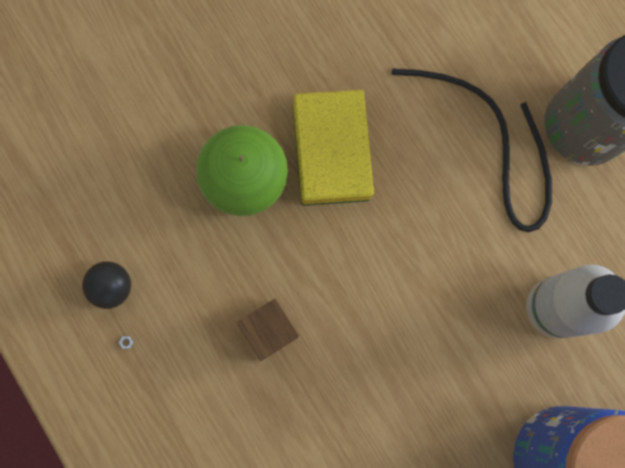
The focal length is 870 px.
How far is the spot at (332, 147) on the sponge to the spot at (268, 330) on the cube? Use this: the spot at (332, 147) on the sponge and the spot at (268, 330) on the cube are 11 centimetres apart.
11 centimetres.
